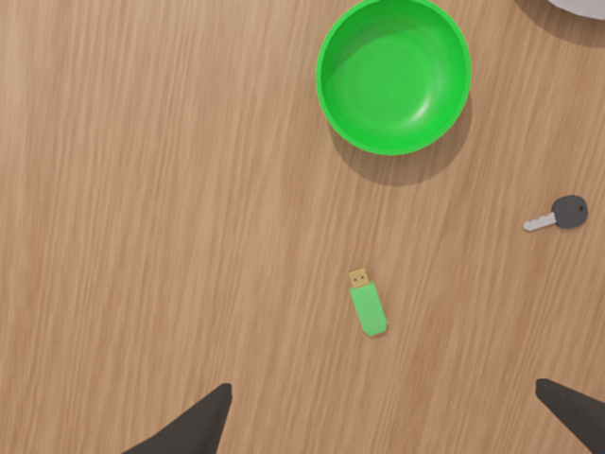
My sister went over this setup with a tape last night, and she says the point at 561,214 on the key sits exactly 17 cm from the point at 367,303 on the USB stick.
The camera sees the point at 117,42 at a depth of 31.1 cm.
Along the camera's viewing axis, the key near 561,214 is 31.8 cm out.
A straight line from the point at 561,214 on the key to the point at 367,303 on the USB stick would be 17 cm long.
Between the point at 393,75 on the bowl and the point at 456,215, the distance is 12.1 cm.
